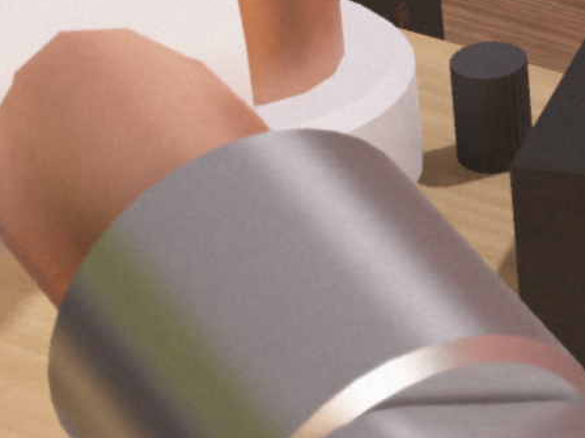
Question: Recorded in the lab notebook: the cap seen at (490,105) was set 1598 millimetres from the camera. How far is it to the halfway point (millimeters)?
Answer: 799

